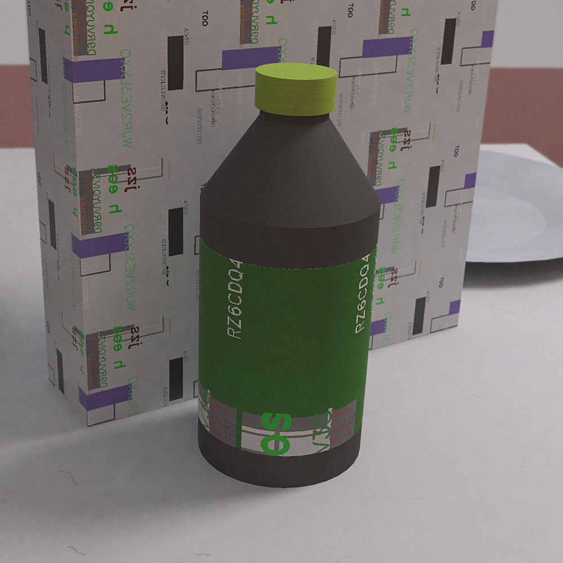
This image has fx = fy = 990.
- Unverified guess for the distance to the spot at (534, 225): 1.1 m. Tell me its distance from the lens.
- 0.678 m
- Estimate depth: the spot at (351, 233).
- 0.359 m
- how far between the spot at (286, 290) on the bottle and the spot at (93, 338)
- 0.098 m
